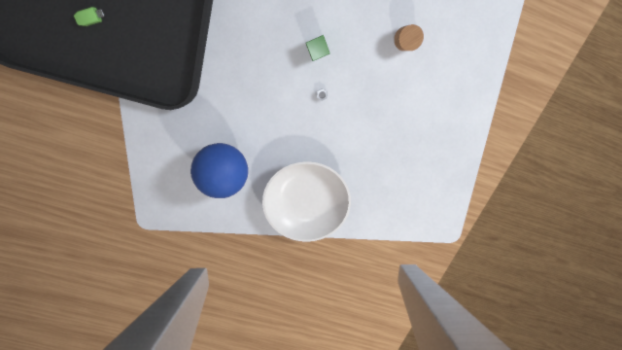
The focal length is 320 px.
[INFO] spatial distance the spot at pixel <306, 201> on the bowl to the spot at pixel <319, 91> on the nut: 6 inches
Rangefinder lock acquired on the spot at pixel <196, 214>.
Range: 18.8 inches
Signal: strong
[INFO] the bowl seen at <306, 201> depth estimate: 18.5 inches
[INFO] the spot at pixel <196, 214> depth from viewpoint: 18.8 inches
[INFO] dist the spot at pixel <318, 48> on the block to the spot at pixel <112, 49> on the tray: 9.9 inches
